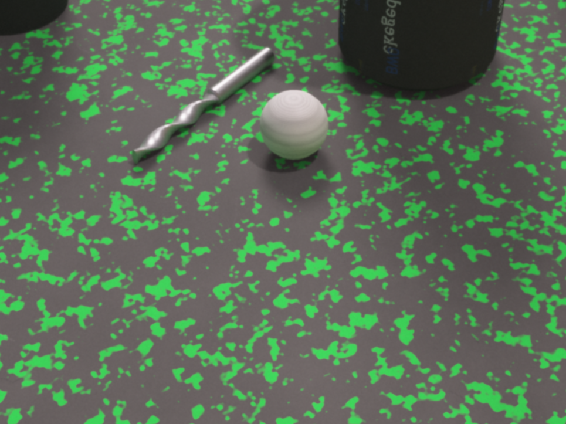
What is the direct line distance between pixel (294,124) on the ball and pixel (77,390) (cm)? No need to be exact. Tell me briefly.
Just about 12 centimetres.

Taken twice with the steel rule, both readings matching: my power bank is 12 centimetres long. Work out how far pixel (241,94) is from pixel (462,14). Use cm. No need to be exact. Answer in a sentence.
That's roughly 9 centimetres.

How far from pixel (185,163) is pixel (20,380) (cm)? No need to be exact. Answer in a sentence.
My estimate is 11 centimetres.

